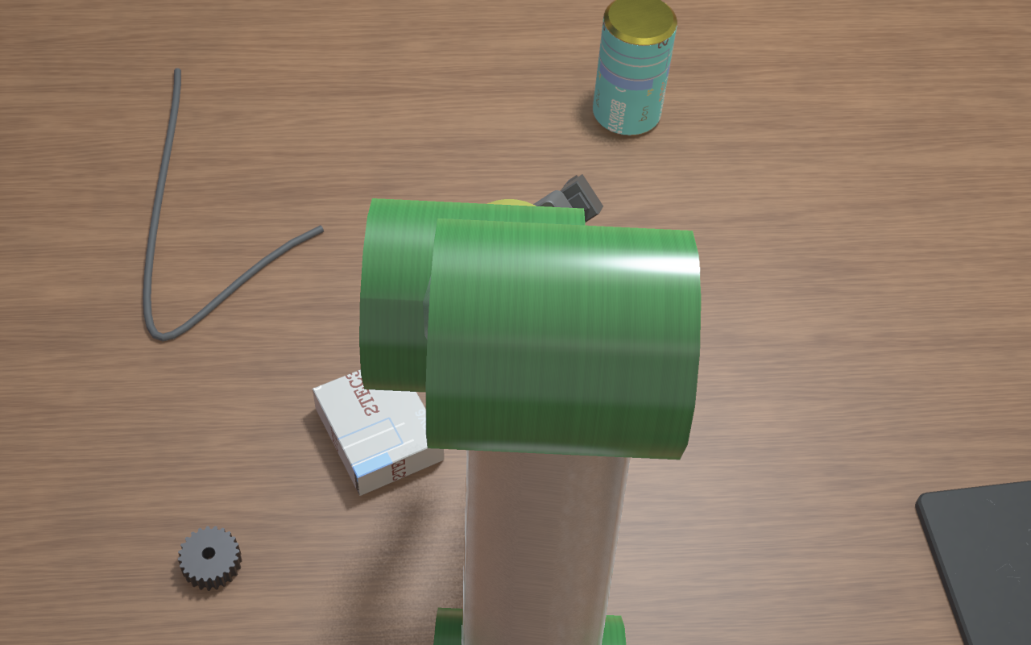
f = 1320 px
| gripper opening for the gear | 43 millimeters |
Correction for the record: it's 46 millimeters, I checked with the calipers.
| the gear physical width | 46 millimeters |
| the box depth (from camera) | 1087 millimeters |
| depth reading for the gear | 1027 millimeters |
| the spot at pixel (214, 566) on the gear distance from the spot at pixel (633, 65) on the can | 599 millimeters |
